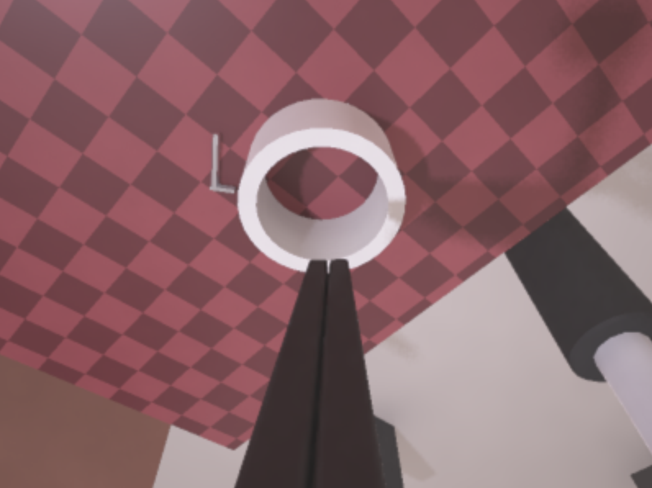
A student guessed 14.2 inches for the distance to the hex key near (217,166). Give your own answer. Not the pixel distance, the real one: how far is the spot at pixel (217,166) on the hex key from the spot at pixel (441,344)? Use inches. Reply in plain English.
Measured in 3D, the distance from the spot at pixel (217,166) on the hex key to the spot at pixel (441,344) is 64.2 inches.
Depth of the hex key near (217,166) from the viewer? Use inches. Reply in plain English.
The hex key near (217,166) sits 11.5 inches from the camera.
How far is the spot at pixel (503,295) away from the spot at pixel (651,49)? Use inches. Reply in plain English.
The 3D distance between the spot at pixel (503,295) and the spot at pixel (651,49) comes to 58.1 inches.
